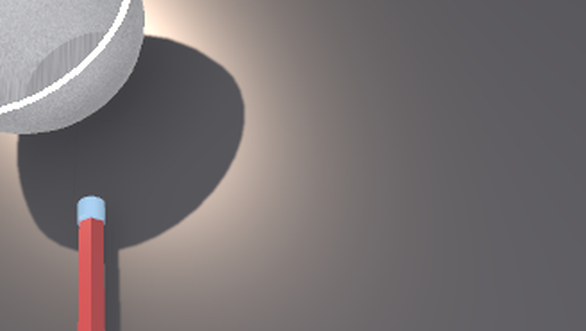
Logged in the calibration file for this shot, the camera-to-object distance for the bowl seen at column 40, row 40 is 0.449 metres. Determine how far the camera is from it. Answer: 0.449 metres
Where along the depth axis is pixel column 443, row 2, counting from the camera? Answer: 0.369 metres
